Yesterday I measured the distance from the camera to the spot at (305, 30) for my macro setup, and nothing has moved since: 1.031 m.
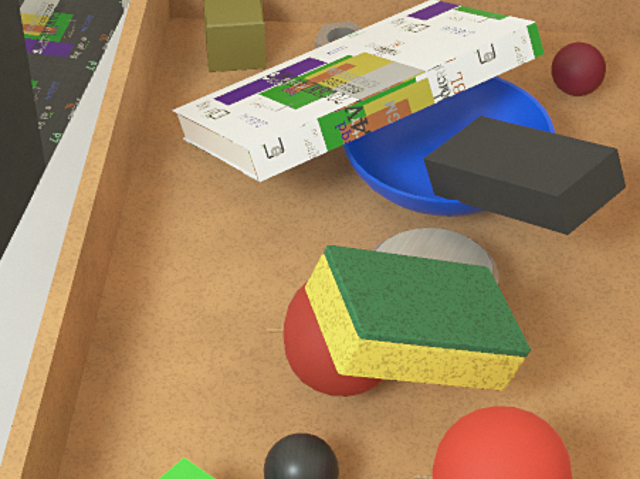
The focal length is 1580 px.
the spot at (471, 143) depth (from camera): 0.855 m.
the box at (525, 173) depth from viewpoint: 0.812 m.
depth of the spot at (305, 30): 1.031 m.
